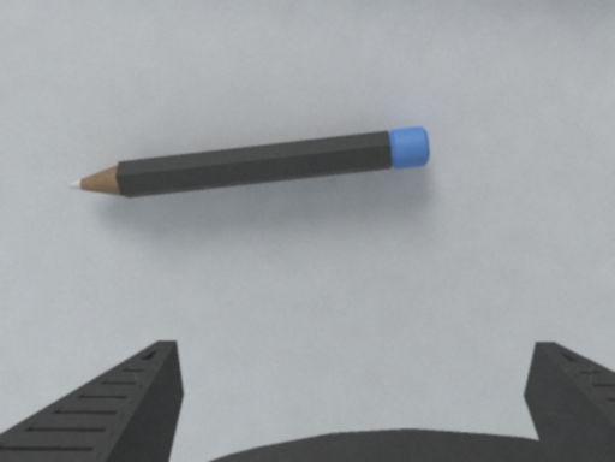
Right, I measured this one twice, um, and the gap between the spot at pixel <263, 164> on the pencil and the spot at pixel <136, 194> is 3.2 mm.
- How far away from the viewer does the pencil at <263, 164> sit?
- about 12 centimetres
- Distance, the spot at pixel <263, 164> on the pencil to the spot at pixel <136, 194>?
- That 3.2 mm doesn't fit this picture. I'd estimate 3.2 centimetres.
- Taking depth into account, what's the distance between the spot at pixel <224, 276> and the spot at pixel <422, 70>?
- about 7.3 centimetres
